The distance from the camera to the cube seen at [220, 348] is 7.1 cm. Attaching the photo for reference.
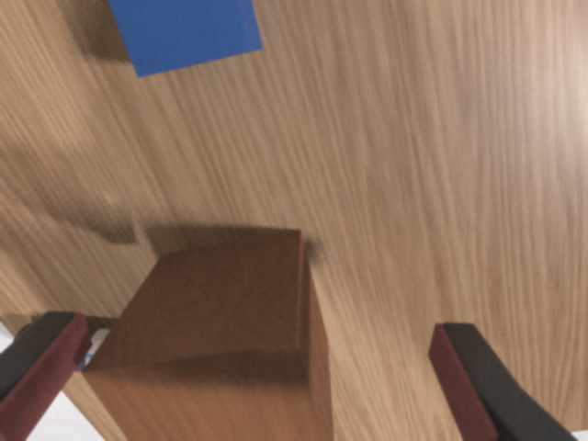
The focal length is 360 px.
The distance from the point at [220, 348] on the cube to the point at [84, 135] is 7.1 cm.
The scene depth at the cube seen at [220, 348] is 7.1 cm.
